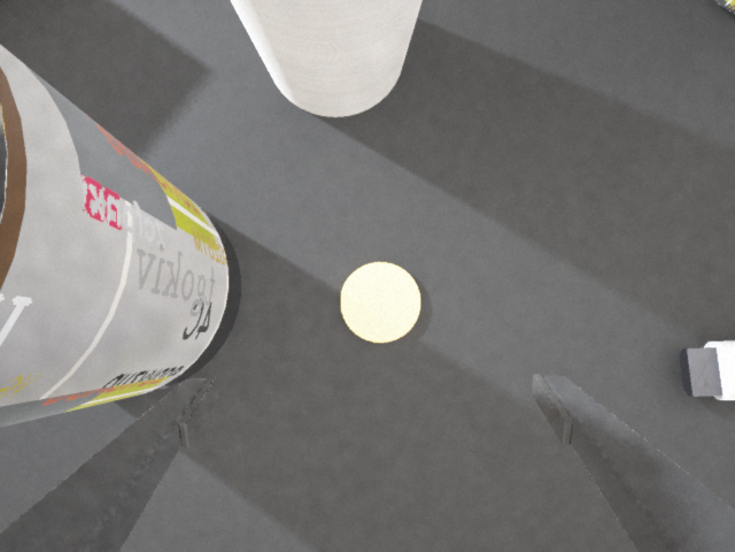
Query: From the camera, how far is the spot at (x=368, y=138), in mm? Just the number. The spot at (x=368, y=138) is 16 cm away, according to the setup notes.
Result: 160
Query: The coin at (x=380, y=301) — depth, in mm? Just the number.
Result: 151
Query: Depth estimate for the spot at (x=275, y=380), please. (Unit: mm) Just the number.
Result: 149
